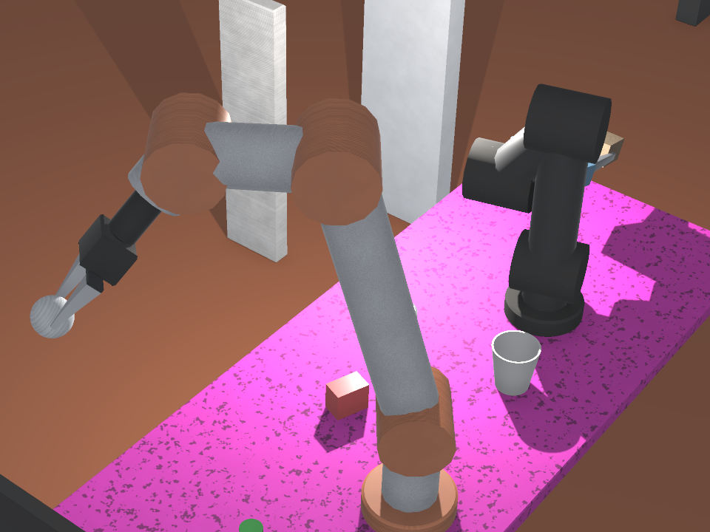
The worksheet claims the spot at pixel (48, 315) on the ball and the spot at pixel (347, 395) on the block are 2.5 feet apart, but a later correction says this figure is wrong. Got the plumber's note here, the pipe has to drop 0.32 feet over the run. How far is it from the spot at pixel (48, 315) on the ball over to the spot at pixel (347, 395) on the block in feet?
1.8 feet.

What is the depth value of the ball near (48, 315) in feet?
6.2 feet.

